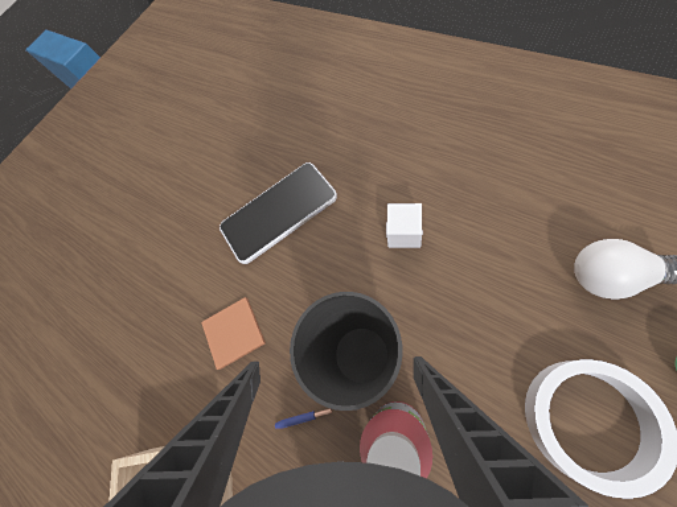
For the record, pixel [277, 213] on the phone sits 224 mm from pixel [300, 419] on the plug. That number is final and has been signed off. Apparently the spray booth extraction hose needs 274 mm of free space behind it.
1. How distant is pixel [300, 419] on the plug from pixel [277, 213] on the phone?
The answer is 224 mm.
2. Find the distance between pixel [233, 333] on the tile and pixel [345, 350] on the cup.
I get 124 mm.
